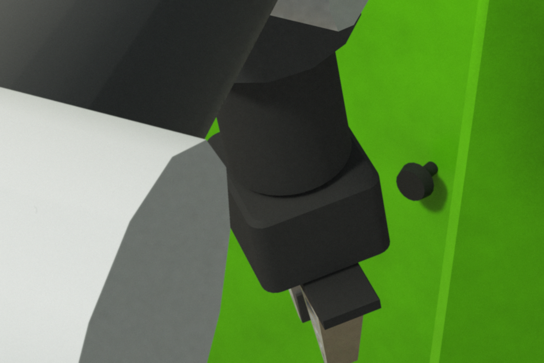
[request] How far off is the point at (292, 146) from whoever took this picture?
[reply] 0.761 meters.
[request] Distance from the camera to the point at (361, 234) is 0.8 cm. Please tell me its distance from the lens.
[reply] Roughly 0.795 meters. The 0.8 cm figure must have the wrong number or unit.
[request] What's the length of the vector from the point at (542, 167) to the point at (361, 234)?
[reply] 0.292 meters.
